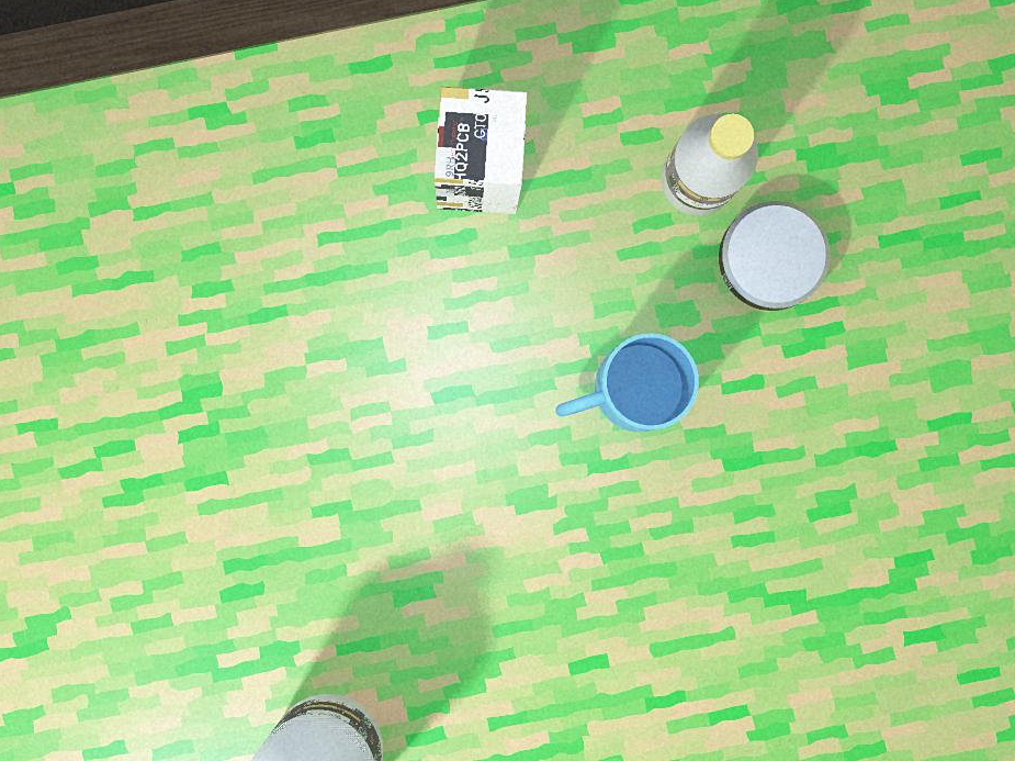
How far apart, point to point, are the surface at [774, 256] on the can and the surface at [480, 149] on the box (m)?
0.28 m
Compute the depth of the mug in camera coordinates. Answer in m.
1.81 m
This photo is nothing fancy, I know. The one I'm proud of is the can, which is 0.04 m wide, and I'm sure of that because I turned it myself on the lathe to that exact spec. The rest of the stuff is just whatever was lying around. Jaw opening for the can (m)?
0.04 m
